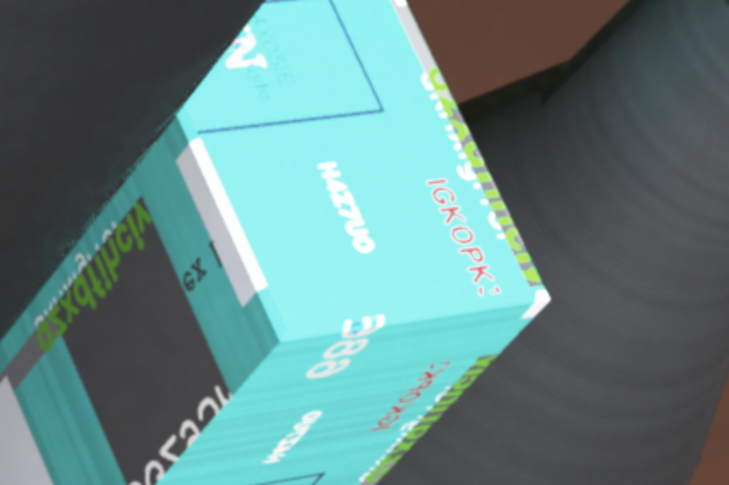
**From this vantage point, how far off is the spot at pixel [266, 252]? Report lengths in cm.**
44.8 centimeters.

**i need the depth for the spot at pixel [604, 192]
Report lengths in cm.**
48.3 centimeters.

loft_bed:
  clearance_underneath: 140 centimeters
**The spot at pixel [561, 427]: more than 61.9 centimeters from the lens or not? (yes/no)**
No.

